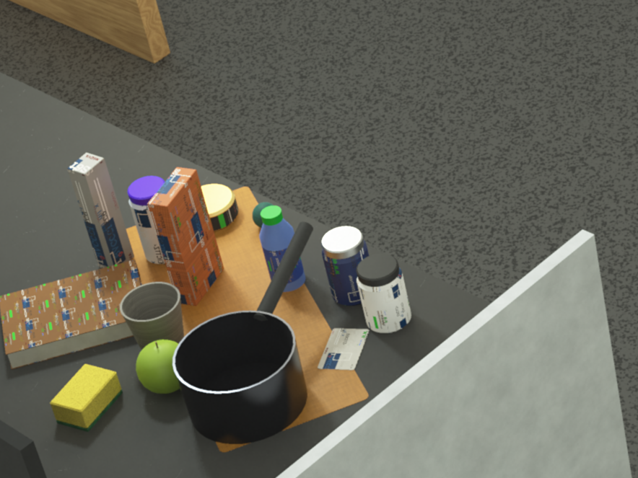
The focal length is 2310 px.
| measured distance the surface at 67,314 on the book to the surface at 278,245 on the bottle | 0.33 m |
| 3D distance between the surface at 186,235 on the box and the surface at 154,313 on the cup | 0.12 m |
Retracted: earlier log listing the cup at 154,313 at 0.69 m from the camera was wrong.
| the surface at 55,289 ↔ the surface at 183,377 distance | 0.35 m |
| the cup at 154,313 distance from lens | 3.32 m |
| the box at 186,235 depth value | 3.32 m |
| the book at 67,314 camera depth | 3.37 m |
